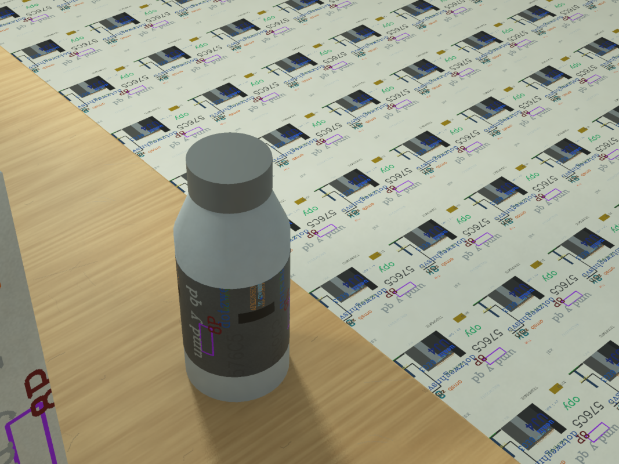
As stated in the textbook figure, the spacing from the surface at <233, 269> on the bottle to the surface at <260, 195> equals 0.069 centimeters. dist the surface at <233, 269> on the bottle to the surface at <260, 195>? It looks closer to 2.9 centimeters, so I'd double-check that 0.069 centimeters.
